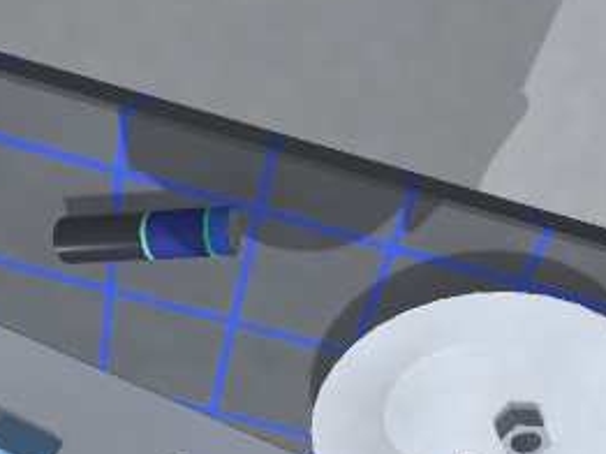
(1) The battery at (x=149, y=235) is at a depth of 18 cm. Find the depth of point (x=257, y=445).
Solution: ~23.9 cm
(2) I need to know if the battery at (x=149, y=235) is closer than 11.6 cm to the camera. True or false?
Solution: false
